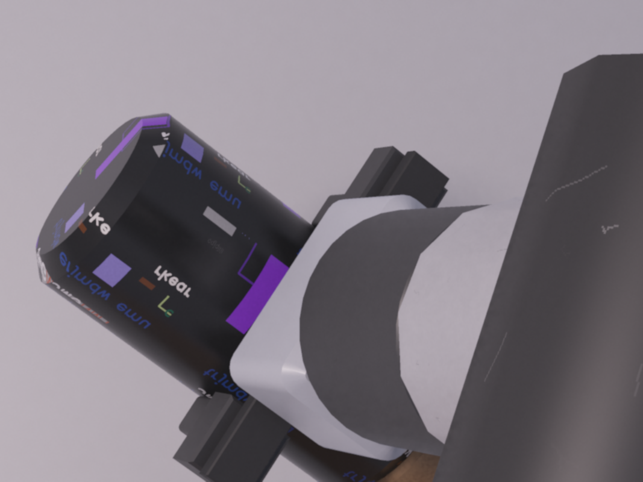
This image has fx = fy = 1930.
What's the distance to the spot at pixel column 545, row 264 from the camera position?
roughly 14.2 inches
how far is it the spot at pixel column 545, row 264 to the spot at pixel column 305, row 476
roughly 14.4 inches
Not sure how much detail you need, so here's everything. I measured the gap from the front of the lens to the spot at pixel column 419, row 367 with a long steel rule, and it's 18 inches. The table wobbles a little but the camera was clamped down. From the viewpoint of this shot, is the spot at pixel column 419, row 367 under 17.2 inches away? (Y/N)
N
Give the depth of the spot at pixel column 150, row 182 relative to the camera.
roughly 23.1 inches
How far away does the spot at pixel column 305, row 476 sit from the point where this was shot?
roughly 30.4 inches
